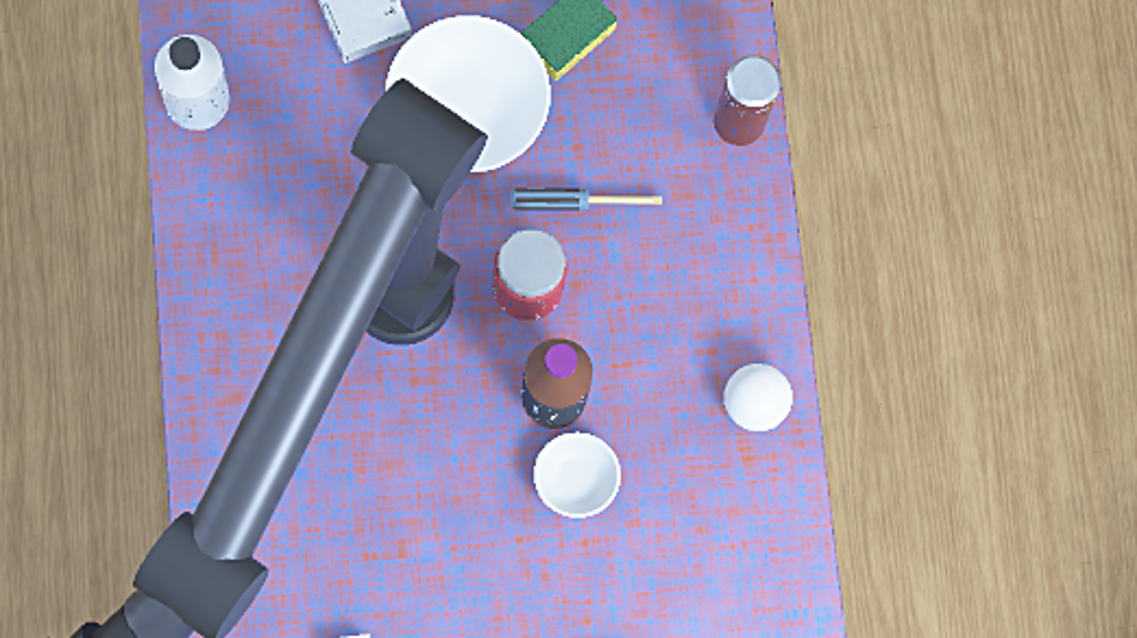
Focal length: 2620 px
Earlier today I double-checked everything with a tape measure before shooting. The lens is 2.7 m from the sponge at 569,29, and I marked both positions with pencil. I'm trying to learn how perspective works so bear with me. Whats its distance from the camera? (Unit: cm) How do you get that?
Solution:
Distance from the camera ≈ 270.0 cm (from the question)
So the depth is 270.0 cm.
